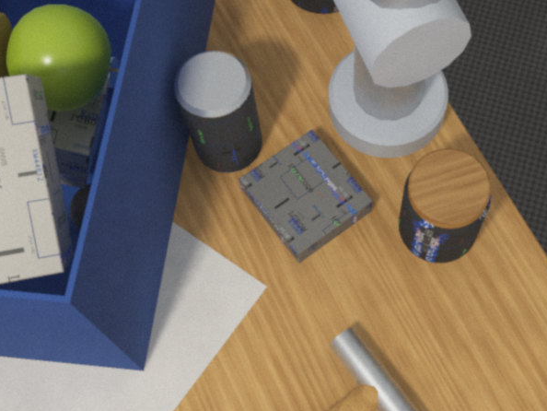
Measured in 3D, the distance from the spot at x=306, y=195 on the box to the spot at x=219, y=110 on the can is 12cm.
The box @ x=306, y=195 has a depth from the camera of 77cm.
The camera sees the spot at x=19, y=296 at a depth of 55cm.
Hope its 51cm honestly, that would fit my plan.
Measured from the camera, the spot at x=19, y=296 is 55cm away.
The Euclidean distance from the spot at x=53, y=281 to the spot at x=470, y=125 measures 96cm.
